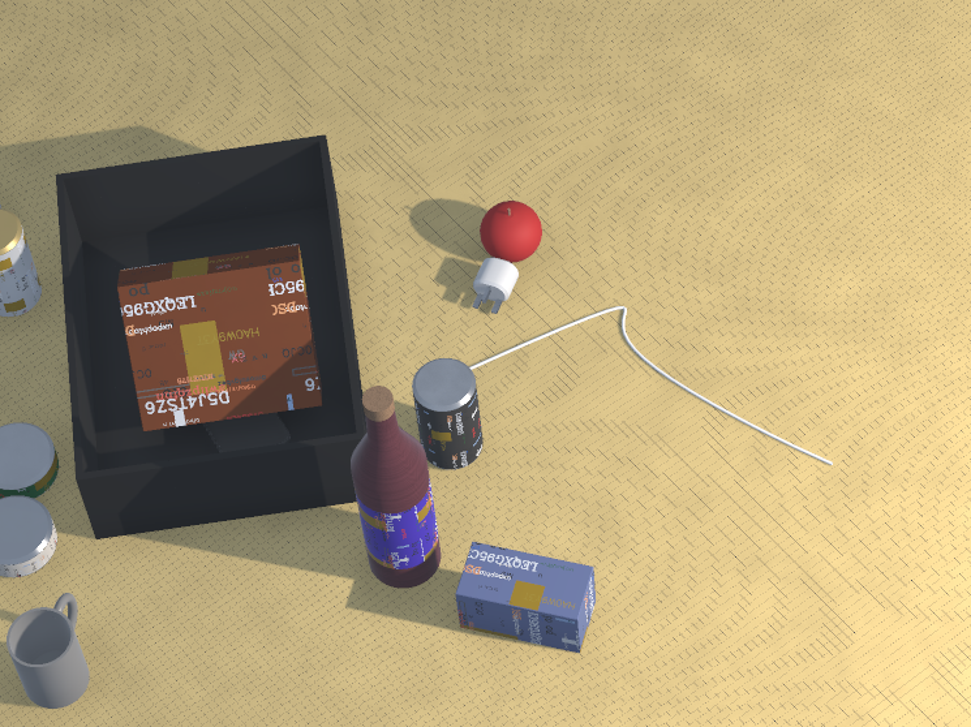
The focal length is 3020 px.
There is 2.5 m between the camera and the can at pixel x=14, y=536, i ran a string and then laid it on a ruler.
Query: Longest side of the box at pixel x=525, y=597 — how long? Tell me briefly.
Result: The overall length of the box at pixel x=525, y=597 works out to 0.1 m.
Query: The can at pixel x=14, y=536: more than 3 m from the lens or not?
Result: No
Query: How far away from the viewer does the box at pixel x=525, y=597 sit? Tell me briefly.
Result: Relative to the camera, the box at pixel x=525, y=597 sits at a depth of 2.4 m.
